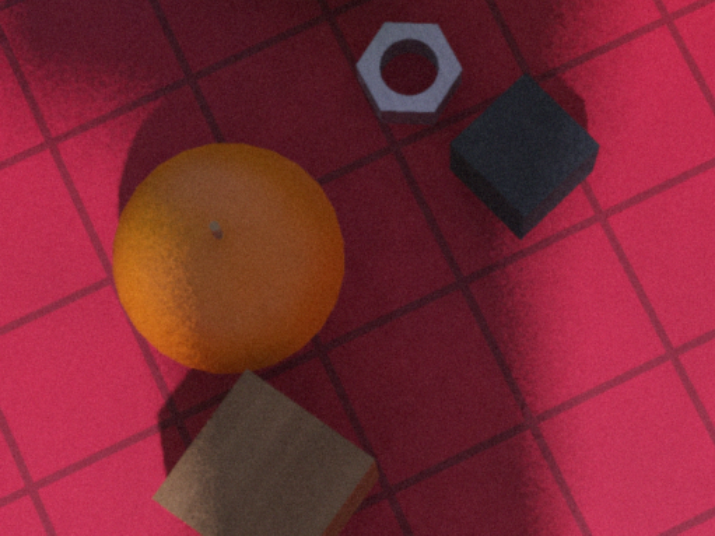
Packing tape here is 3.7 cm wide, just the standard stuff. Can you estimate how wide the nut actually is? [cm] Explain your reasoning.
Depth ≈ 59.8 cm
Edges: (357, 73), (461, 73)
Size in the image = 461 - 357 = 104 px
Focal length ≈ 2140 px
Real size = depth × size in the image / focal length = 59.8 × 104 / 2140 = 2.9 cm
